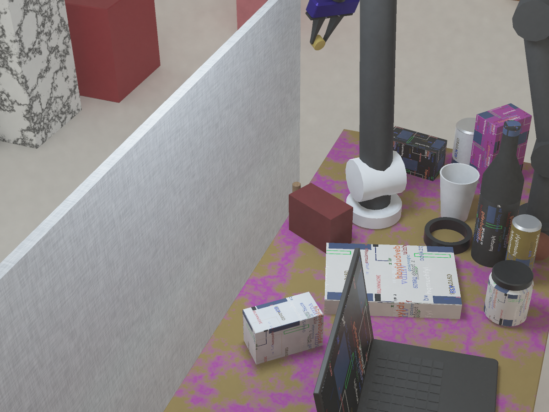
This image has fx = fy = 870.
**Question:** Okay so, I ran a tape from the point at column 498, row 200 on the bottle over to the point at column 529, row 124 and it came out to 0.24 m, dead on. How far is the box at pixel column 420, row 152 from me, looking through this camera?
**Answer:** 1.43 m

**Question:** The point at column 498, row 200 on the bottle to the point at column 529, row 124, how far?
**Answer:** 0.24 m

